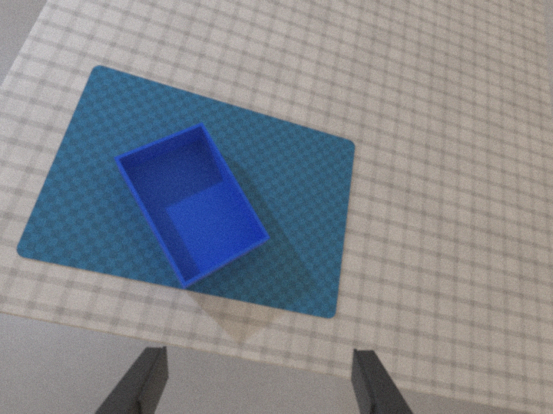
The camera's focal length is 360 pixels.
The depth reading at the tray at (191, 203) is 18.3 inches.
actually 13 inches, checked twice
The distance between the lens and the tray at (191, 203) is 13 inches.
